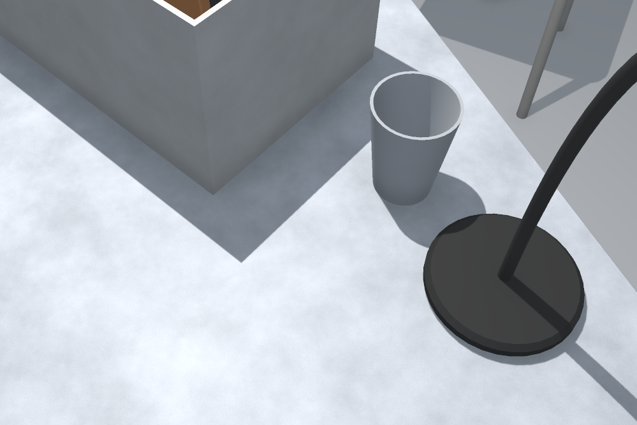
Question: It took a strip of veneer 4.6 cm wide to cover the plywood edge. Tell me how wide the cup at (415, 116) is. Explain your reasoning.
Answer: Distance from the camera ≈ 69.5 cm
Opposite edges: (371, 138), (453, 138)
Apparent size = 453 − 371 = 82 px
Focal length ≈ 790 px
Actual size = distance from the camera × apparent size ÷ focal length = 69.5 × 82 ÷ 790 = 7.2 cm
